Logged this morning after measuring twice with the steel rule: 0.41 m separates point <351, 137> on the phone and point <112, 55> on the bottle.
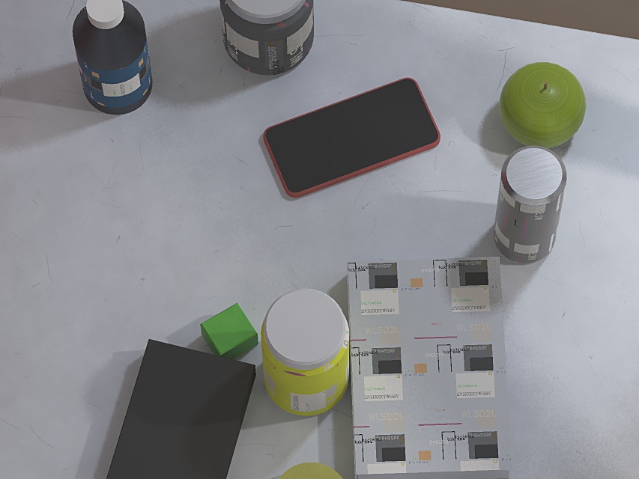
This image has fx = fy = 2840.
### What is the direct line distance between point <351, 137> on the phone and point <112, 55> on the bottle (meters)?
0.41 m

